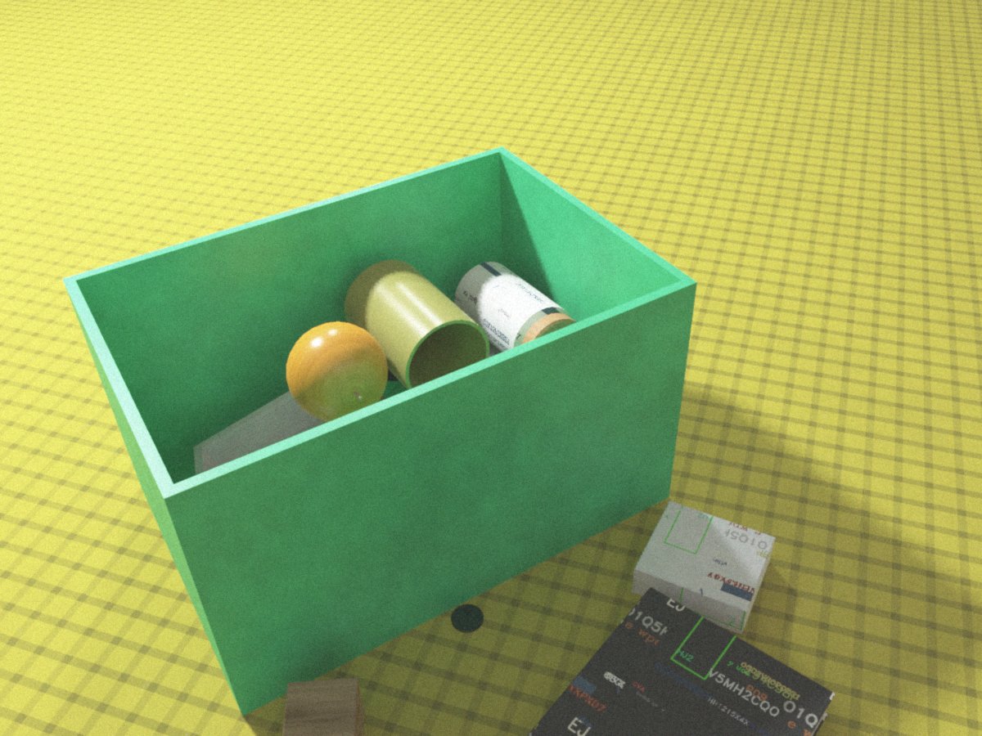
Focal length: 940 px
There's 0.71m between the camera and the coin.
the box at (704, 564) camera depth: 0.71m
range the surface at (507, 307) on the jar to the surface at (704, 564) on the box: 0.26m
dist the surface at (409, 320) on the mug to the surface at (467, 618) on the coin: 0.23m
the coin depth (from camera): 0.71m
